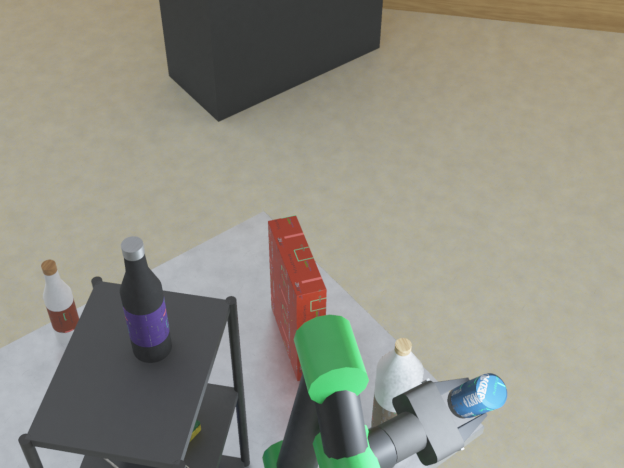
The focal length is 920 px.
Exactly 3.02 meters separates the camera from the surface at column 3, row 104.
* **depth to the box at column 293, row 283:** 1.44 meters
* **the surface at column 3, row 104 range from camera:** 3.02 meters
